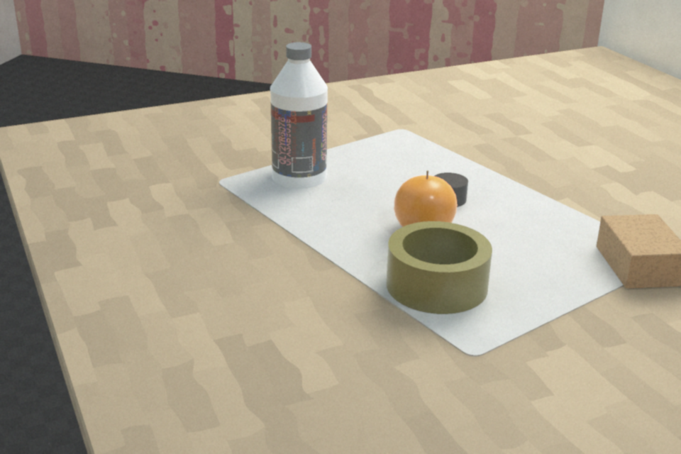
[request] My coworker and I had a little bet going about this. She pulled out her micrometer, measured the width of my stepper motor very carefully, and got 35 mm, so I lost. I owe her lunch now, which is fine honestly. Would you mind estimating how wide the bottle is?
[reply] Roughly 67 mm.
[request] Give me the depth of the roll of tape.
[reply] Roughly 875 mm from the viewpoint.
